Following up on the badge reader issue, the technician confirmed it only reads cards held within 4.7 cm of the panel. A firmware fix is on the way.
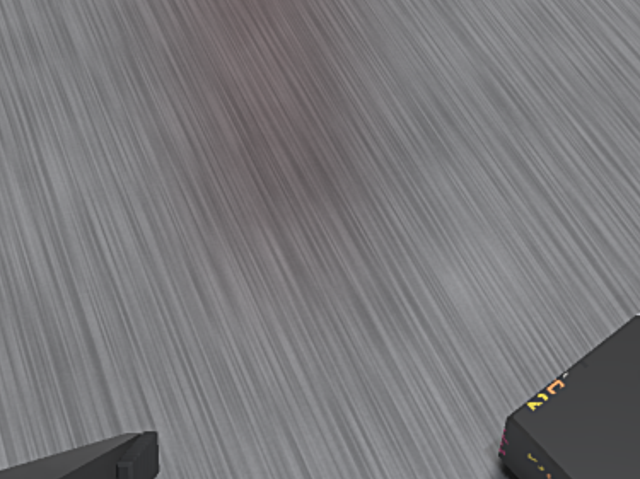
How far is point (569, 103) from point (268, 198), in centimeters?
9.4 centimeters
